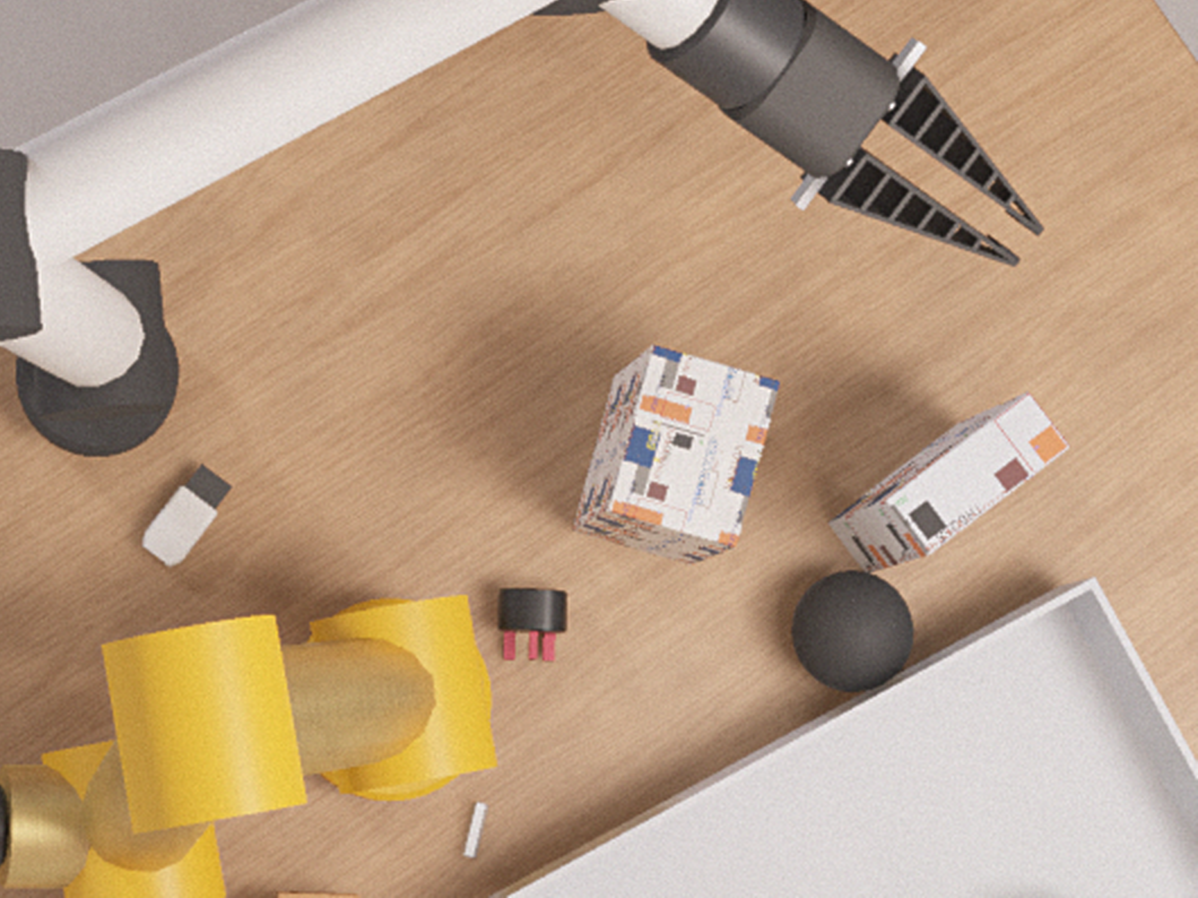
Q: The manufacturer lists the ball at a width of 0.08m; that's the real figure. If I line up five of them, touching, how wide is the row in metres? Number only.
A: 0.4
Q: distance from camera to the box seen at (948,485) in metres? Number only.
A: 2.67
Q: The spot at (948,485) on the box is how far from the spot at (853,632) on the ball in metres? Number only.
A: 0.16
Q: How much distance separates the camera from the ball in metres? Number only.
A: 2.79
